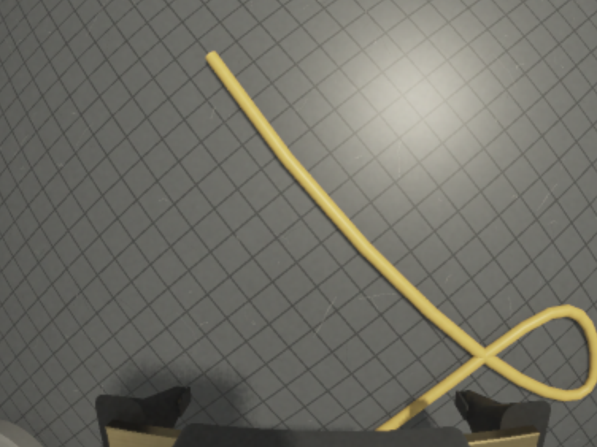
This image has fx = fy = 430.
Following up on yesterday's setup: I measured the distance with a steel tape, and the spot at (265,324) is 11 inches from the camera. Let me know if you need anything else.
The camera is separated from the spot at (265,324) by 11 inches.
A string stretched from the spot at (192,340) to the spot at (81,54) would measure 8.9 inches.
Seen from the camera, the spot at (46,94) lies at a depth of 11.4 inches.
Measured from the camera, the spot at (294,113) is 10.7 inches away.
